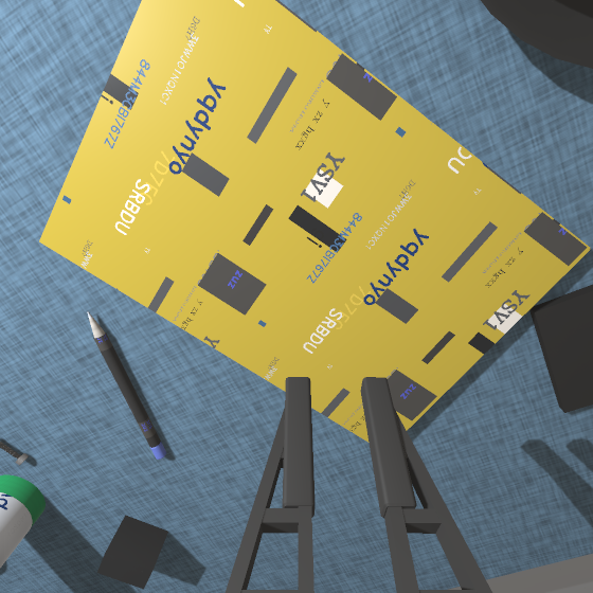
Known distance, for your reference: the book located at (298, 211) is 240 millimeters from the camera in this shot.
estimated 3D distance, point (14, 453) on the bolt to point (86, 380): 106 millimeters.
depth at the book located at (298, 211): 240 millimeters.
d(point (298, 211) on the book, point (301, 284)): 48 millimeters.
